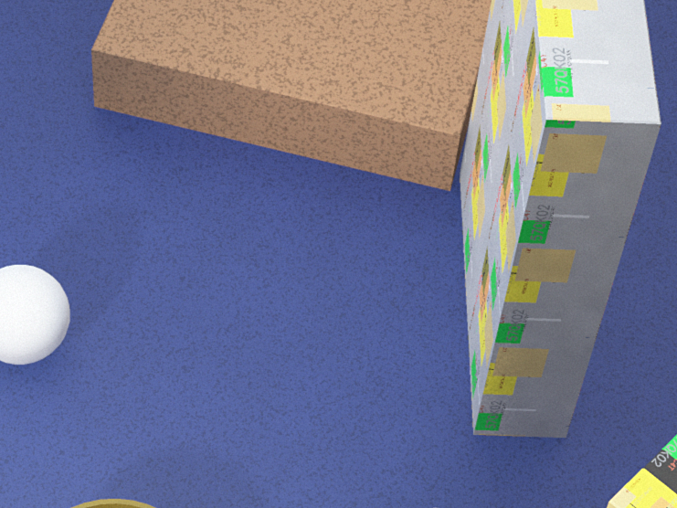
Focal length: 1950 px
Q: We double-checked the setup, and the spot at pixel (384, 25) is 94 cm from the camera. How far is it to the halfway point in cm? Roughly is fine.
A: 47 cm
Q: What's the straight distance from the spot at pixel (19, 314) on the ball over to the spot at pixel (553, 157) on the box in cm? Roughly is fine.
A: 26 cm
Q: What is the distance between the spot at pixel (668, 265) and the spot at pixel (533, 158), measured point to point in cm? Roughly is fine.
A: 23 cm
